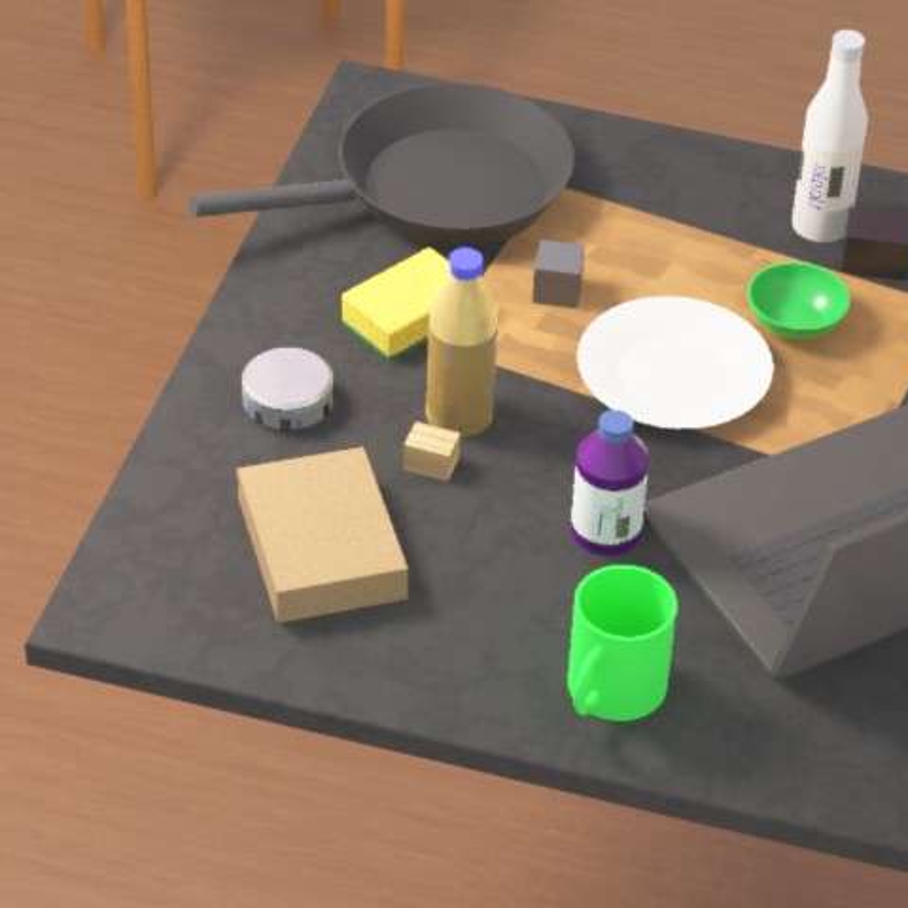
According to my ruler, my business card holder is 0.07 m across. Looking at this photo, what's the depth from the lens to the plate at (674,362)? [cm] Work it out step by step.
Real size ≈ 18.4 cm
Opposite edges: (579, 362), (770, 362)
Size in pixels = 770 - 579 = 191 px
Focal length ≈ 2870 px
Depth = focal length × real size / size in pixels = 2870 × 18.4 / 191 = 276.5 cm
